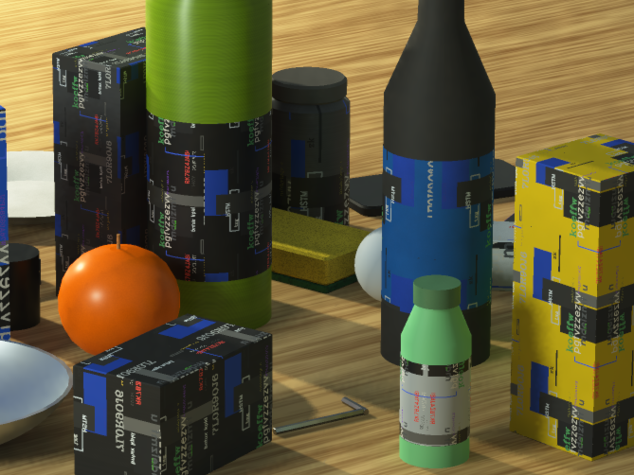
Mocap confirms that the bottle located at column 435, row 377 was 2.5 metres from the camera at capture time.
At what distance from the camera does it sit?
2.5 metres
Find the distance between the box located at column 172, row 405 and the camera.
2.5 metres
